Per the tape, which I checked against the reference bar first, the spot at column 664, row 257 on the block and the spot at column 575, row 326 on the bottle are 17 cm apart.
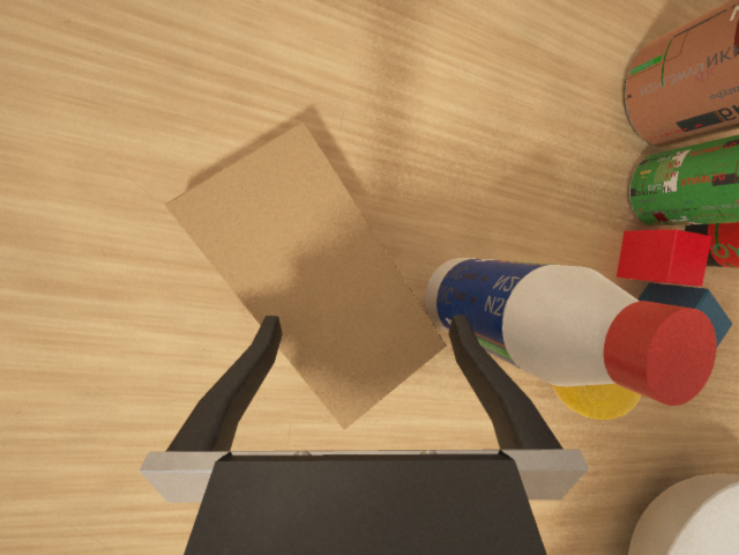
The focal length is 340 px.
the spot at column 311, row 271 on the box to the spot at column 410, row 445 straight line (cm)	13.8
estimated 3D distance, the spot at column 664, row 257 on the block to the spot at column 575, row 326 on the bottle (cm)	17
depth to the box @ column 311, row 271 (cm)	16.5
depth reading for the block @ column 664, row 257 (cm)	22.6
